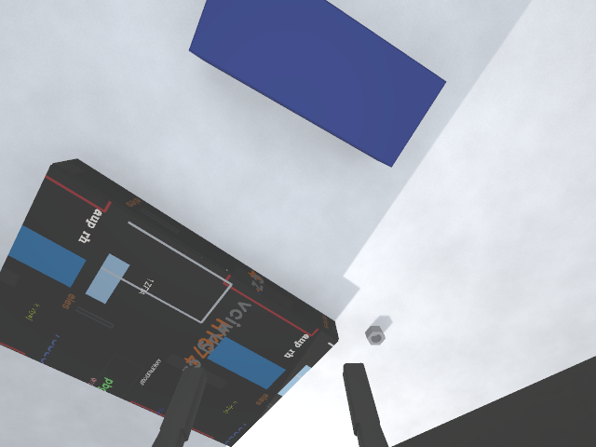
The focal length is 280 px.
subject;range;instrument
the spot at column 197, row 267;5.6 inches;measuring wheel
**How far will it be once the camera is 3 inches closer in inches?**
That would be 2.6 inches.

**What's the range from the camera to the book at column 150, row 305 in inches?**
The book at column 150, row 305 sits 5.9 inches from the camera.

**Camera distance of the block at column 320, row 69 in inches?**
The block at column 320, row 69 has a depth from the camera of 4.2 inches.

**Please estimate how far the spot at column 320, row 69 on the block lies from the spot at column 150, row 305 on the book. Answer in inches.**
Straight-line distance, the spot at column 320, row 69 on the block to the spot at column 150, row 305 on the book: 5.5 inches.

